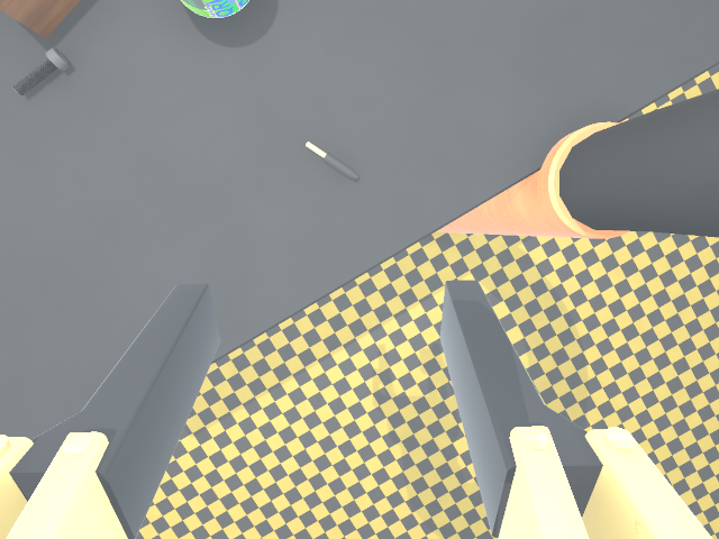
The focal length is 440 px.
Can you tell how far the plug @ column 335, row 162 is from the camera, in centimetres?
34.5 cm

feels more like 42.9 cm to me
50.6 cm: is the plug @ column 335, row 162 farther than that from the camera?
nope

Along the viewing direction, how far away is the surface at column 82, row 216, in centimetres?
35.1 cm

